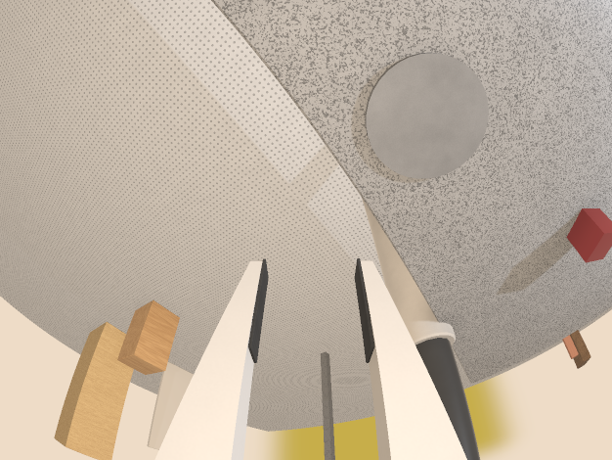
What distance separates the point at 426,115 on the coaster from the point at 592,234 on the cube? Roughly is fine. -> ~11 in
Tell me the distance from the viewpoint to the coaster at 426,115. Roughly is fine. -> ~7 in
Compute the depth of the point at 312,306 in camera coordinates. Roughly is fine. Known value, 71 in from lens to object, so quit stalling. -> 71 in
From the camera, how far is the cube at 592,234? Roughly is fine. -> ~9 in
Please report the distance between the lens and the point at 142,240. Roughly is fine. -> ~56 in
